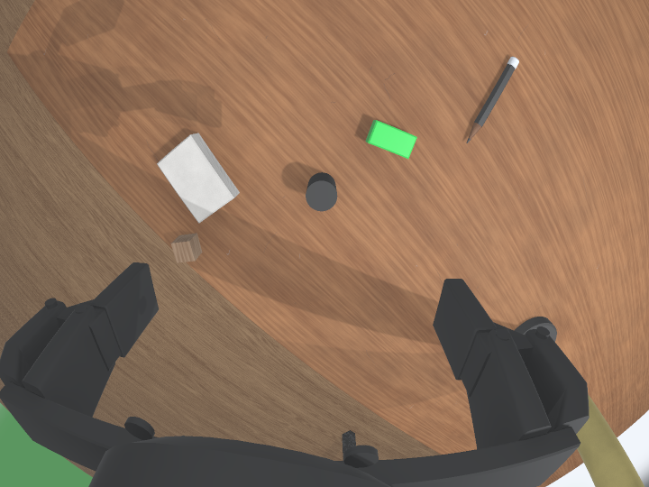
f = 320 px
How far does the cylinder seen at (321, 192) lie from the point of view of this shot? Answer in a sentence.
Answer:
The depth is 0.282 m.
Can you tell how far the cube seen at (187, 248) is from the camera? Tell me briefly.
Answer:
0.323 m.
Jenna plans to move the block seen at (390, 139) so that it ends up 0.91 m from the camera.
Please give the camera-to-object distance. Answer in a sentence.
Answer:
It's 0.283 m away.
